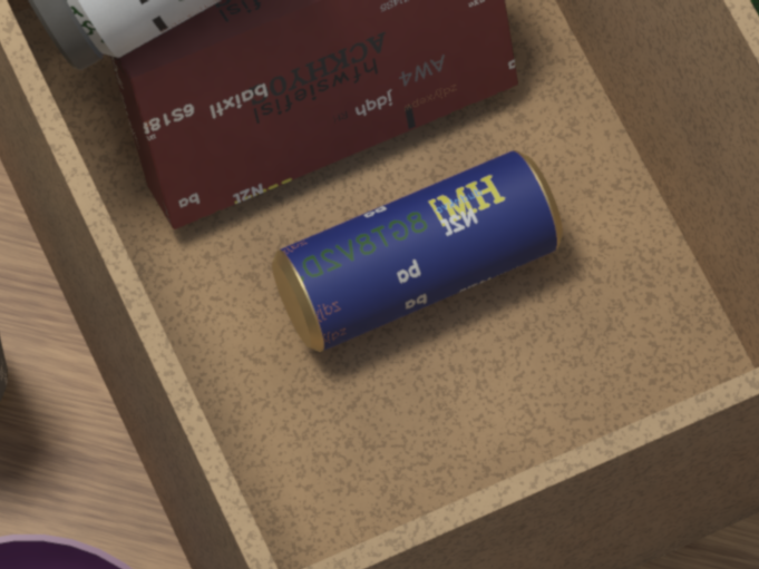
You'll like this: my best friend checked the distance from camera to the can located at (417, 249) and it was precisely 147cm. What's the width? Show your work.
Depth = 147.0 cm (given)
Edge pixels: (397, 200), (440, 300)
Size in the image = √((440 - 397)² + (300 - 200)²) = 109 px
Focal length ≈ 3070 px
Real size = depth · size in the image / focal length = 147.0 · 109 / 3070 = 5.2 cm
